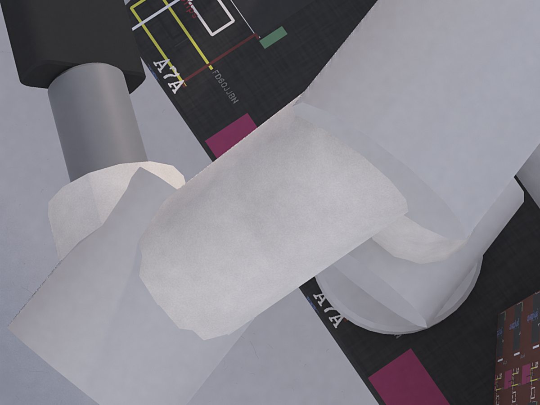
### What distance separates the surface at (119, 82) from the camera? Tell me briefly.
Maybe 87 centimetres.

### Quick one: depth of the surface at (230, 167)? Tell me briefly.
Roughly 75.5 centimetres.

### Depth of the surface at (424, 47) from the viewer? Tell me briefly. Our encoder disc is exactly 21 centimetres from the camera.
The depth is 67.6 centimetres.

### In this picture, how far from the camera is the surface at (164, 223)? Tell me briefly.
It's roughly 77.6 centimetres from the lens.

